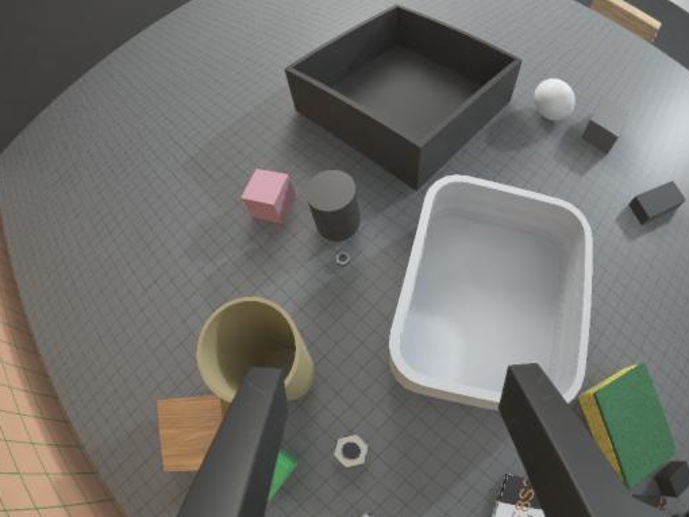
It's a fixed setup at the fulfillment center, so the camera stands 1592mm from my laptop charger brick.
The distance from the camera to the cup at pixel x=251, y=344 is 311mm.
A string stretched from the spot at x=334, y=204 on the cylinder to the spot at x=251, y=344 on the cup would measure 144mm.
